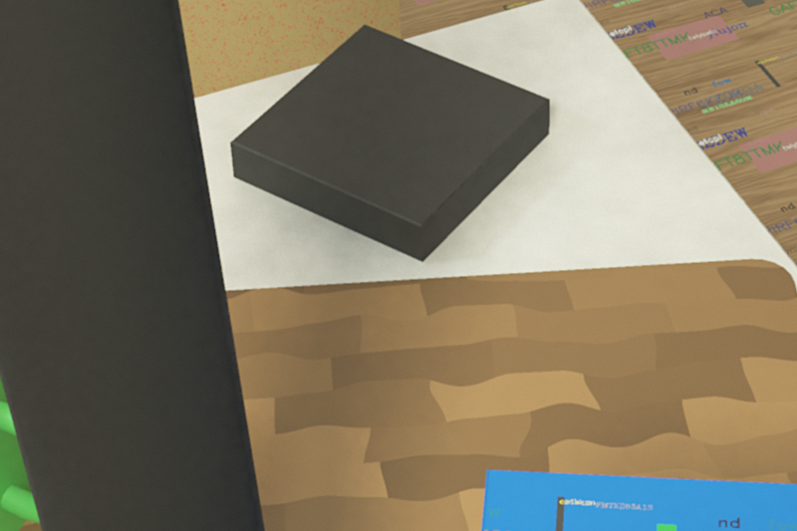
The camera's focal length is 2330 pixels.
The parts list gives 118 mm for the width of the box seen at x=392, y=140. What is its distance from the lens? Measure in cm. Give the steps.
Physical size ≈ 11.8 cm (from the question)
Opposite edges: (288, 91), (498, 186)
Apparent size = √((498 - 288)² + (186 - 91)²) = 230 px
Depth = focal length · physical size / apparent size = 2330 · 11.8 / 230 = 119.5 cm
